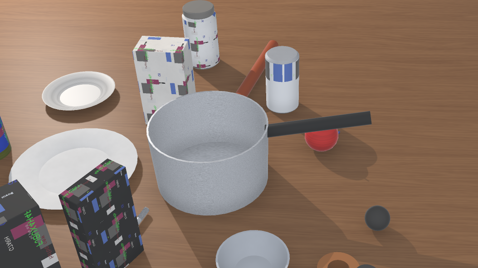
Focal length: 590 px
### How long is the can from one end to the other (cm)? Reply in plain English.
The overall length of the can works out to 13.3 cm.

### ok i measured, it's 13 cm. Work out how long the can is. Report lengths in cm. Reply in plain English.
The longest visible dimension of the can is 13 cm.

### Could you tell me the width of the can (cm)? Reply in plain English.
Edge to edge, the can spans 6.2 cm.

